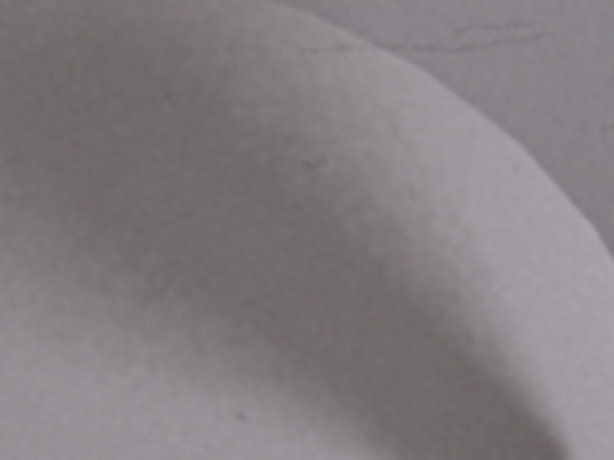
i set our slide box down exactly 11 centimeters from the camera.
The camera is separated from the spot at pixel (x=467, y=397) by 10.5 centimeters.
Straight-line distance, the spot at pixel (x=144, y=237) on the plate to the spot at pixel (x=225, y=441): 2.1 centimeters.
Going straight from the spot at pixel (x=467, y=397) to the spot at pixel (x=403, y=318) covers 1 centimeter.
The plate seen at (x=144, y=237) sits 9.6 centimeters from the camera.
